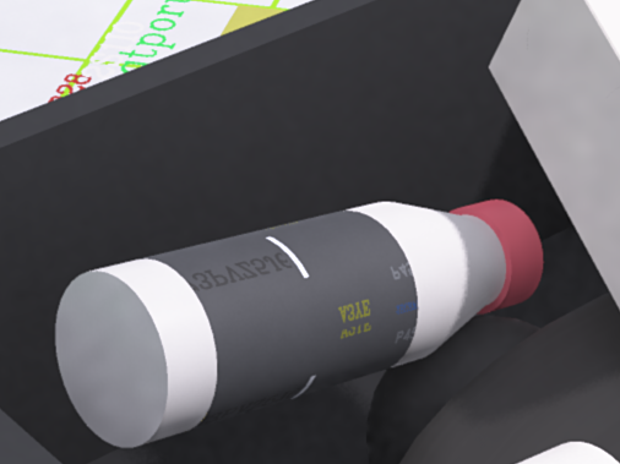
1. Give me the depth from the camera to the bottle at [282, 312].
about 20.7 inches
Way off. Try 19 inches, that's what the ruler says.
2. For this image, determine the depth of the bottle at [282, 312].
19 inches
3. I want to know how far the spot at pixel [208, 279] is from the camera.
about 18.7 inches
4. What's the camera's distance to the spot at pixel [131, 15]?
about 32.1 inches
